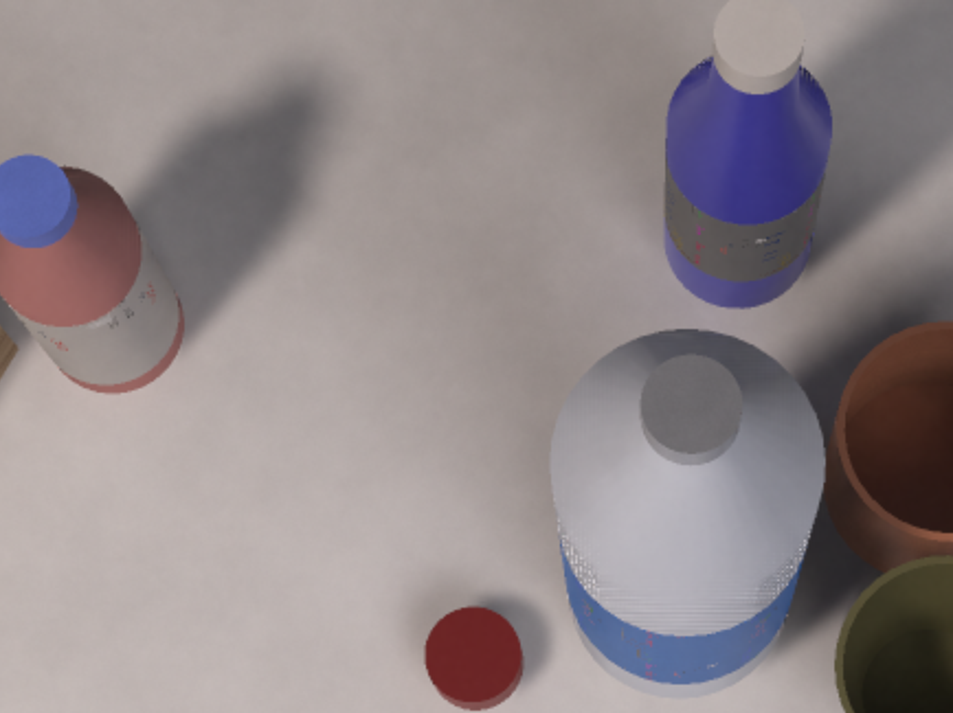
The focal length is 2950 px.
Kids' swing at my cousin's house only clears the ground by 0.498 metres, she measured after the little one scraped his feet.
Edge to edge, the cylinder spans 0.037 metres.
